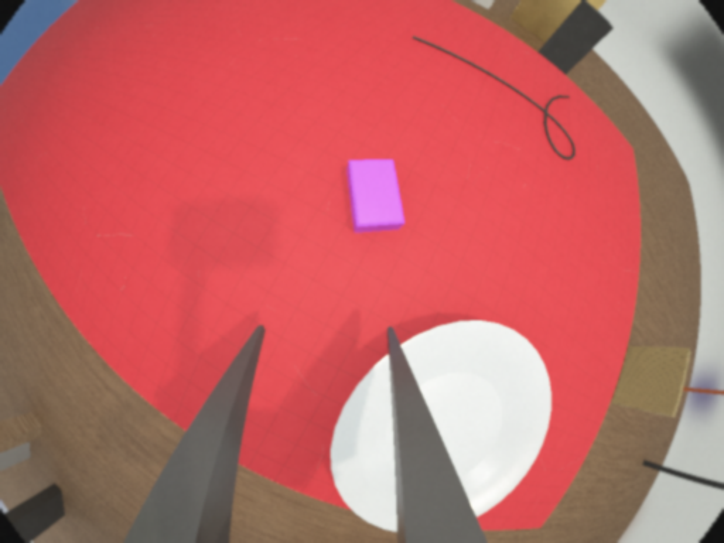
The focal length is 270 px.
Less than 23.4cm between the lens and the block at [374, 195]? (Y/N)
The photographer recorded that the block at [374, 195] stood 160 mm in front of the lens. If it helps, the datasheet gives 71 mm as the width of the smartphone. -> Y.
